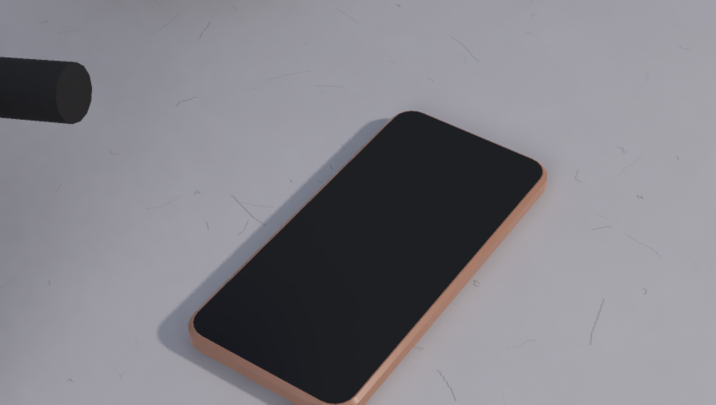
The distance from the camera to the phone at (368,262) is 50cm.
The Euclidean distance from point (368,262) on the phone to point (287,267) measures 3cm.
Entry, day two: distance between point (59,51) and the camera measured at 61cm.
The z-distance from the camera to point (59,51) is 61cm.
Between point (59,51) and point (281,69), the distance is 10cm.
